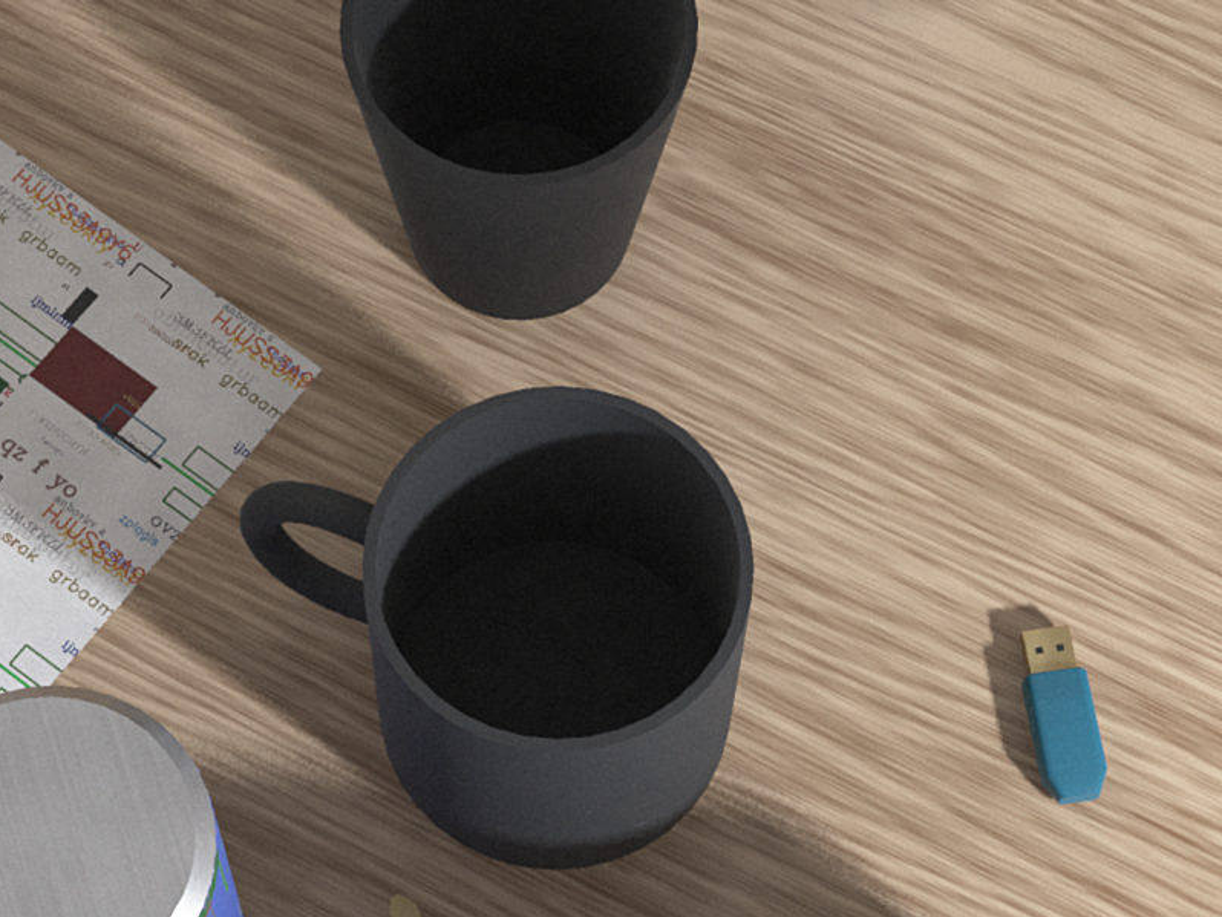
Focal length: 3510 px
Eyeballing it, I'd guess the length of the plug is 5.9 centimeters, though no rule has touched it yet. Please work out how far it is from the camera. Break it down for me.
Physical size ~ 4.5 cm
Endpoints: (1044, 628), (1079, 801)
Size in pixels = sqrt((1079 - 1044)**2 + (801 - 628)**2) = 177 px
Depth = focal length * physical size / size in pixels = 3510 * 4.5 / 177 = 89.2 cm
